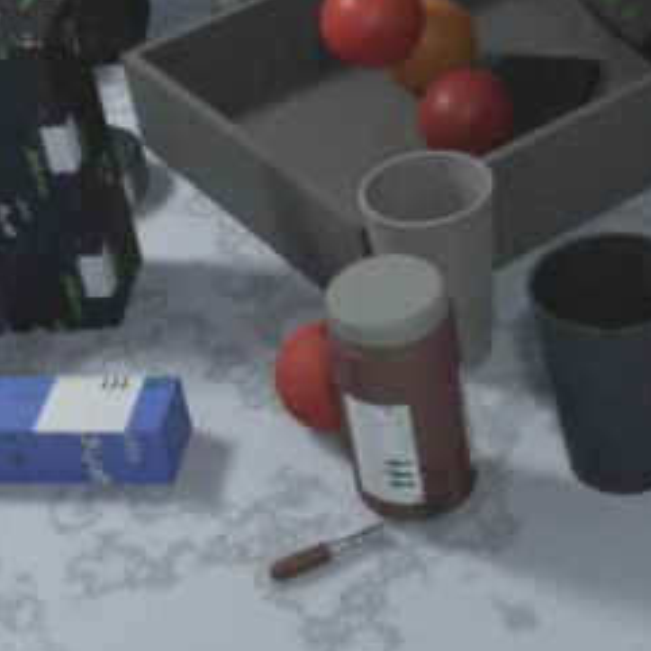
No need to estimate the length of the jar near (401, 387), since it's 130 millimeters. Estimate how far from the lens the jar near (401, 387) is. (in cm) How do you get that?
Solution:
True span ≈ 13.0 cm (your figure)
Endpoints: (382, 258), (419, 520)
Span in pixels = √((419 - 382)² + (520 - 258)²) = 265 px
Focal length ≈ 1650 px
Depth = focal length · true span / span in pixels = 1650 · 13.0 / 265 = 80.9 cm
